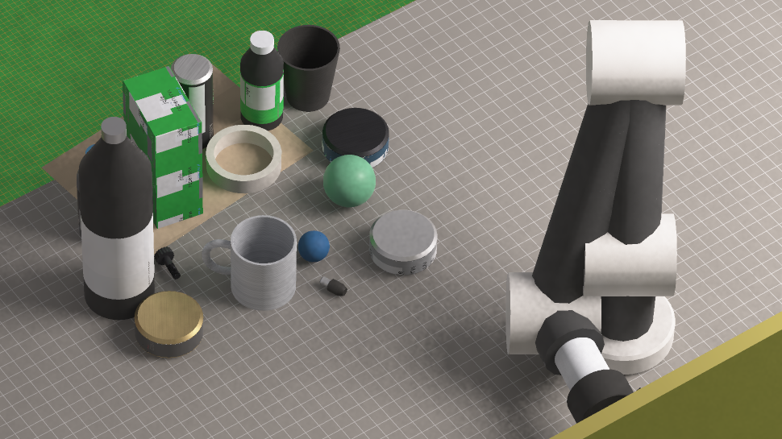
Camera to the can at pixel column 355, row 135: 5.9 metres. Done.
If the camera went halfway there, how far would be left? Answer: Going by the figure you gave, it's 2.95 metres.
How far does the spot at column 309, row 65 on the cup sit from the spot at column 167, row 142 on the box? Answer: It comes to 0.35 metres.
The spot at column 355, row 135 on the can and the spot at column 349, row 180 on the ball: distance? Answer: 0.11 metres
